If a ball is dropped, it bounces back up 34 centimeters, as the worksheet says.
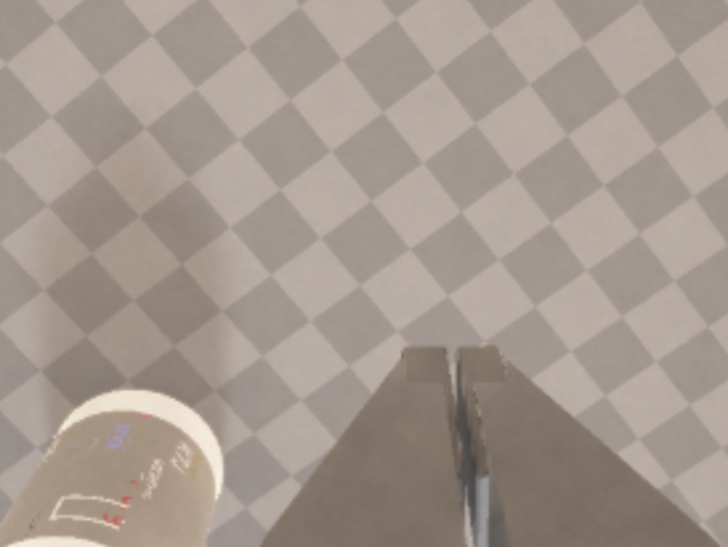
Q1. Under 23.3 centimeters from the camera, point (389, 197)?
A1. No

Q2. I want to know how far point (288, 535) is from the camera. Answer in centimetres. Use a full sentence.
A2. In camera coordinates, point (288, 535) has a depth of 10 centimeters.

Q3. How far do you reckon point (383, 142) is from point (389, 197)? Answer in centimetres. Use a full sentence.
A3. The distance from point (383, 142) to point (389, 197) is 2.1 centimeters.

